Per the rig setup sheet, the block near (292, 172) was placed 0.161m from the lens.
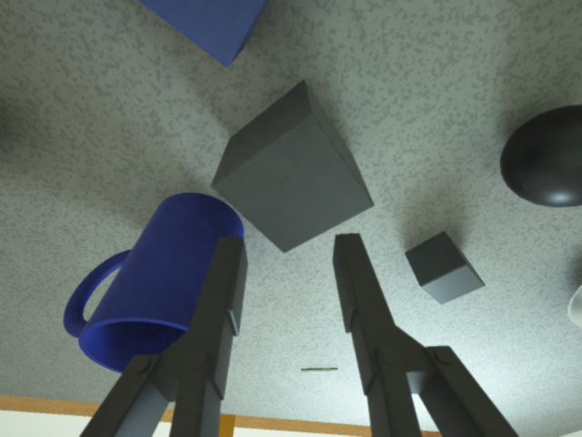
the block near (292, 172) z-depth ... 0.161m
